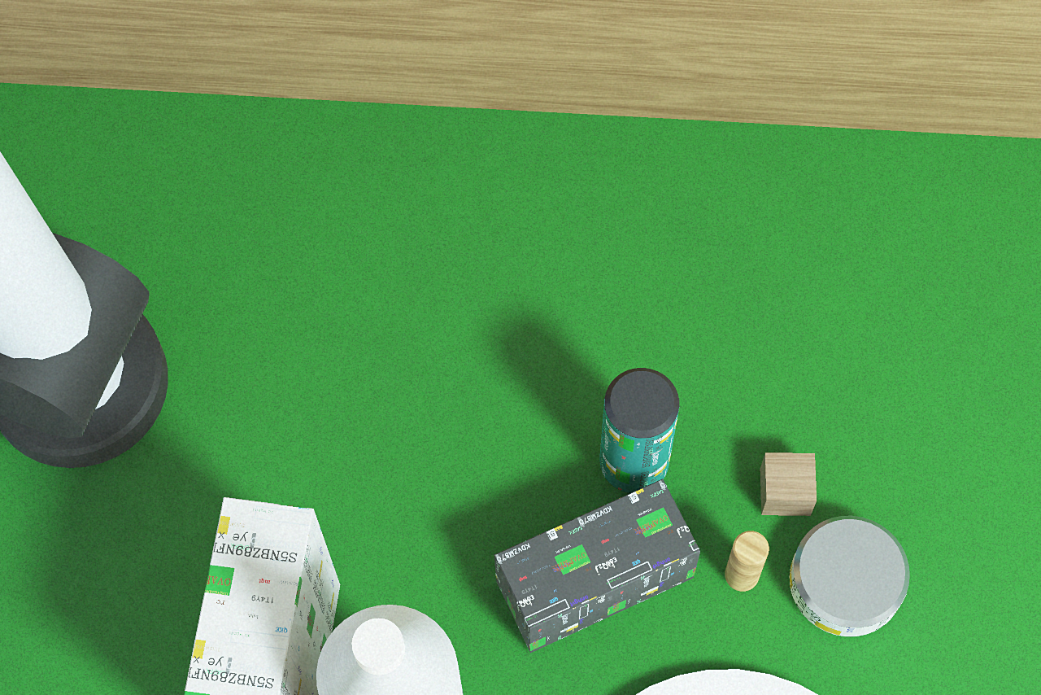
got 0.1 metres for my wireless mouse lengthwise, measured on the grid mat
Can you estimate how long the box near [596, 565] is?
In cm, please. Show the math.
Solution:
Distance ≈ 143.4 cm
Edges: (508, 605), (685, 524)
Size in the image = √((685 − 508)² + (605 − 524)²) = 195 px
Focal length ≈ 2000 px
Physical size = distance × size in the image / focal length = 143.4 × 195 / 2000 = 14.0 cm
